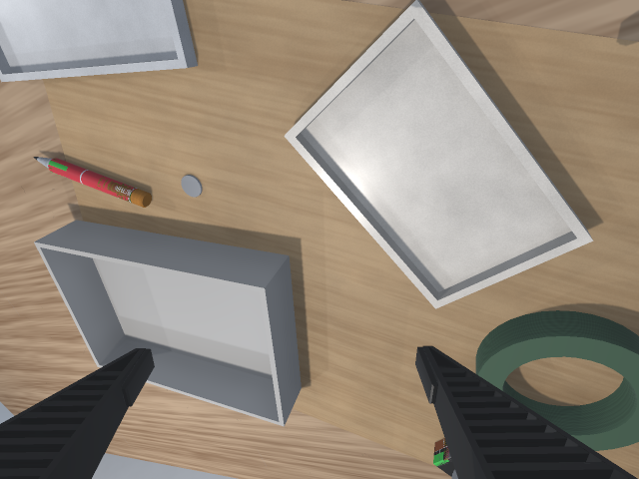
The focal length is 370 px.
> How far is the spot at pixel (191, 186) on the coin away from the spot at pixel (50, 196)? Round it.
18 cm.
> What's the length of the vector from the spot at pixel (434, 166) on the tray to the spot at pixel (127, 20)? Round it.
22 cm.
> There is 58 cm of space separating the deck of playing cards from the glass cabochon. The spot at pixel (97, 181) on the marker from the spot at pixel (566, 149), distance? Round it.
34 cm.
